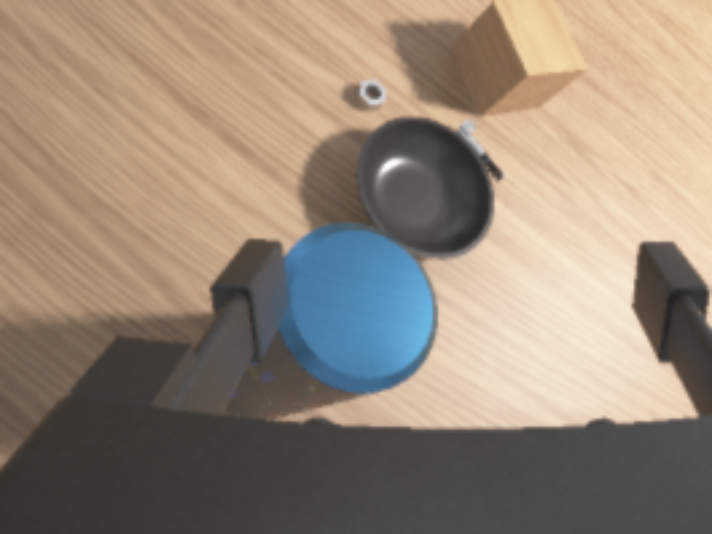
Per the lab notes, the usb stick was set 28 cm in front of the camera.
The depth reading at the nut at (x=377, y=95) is 38 cm.
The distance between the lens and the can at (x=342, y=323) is 19 cm.
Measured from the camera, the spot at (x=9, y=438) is 26 cm away.
